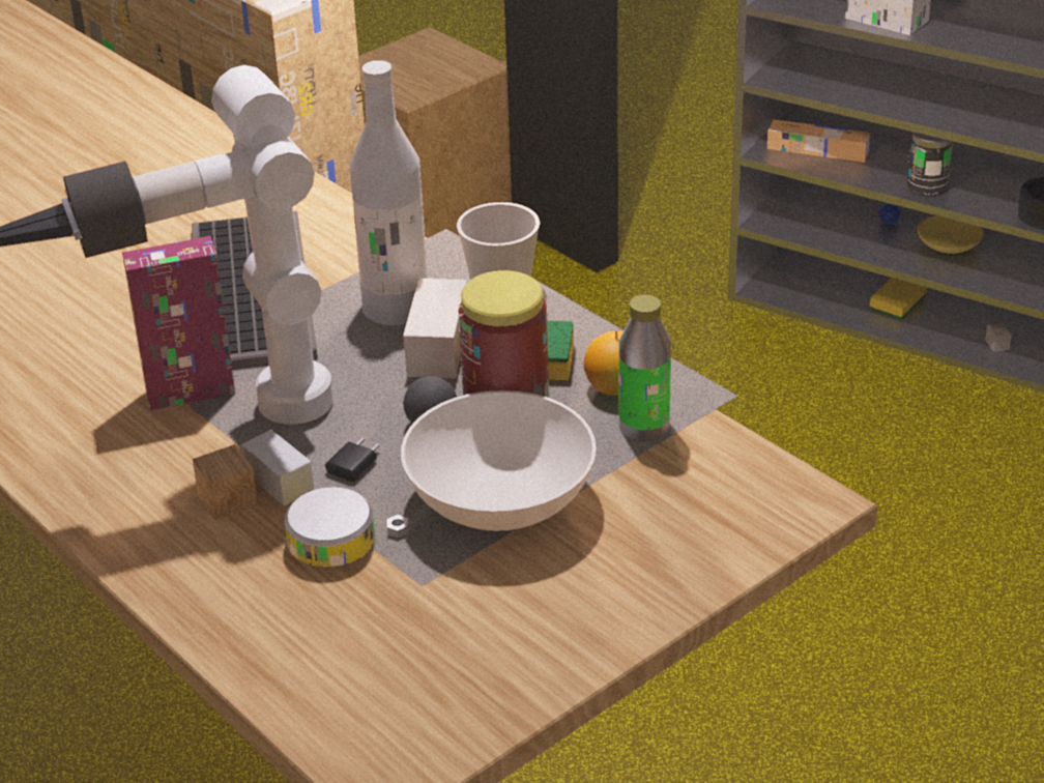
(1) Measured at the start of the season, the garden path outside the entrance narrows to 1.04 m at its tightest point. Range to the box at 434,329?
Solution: roughly 2.03 m
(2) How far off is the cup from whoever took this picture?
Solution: roughly 2.2 m
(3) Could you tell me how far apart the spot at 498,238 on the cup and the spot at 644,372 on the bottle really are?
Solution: roughly 0.36 m
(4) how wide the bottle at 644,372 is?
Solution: roughly 0.05 m
